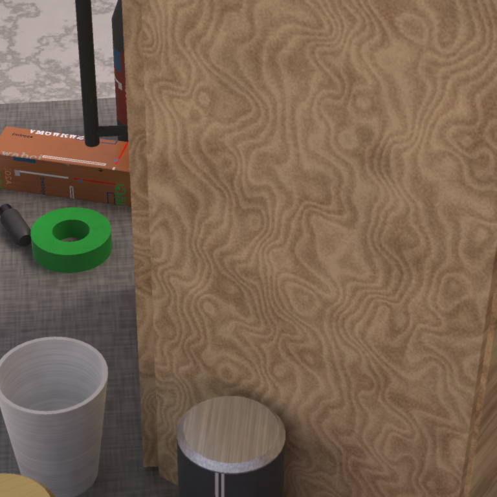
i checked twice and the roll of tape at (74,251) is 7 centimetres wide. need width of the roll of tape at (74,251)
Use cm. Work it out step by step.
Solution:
Real size ~ 7.0 cm, as given
No estimate is needed, so the answer is 7.0 cm.
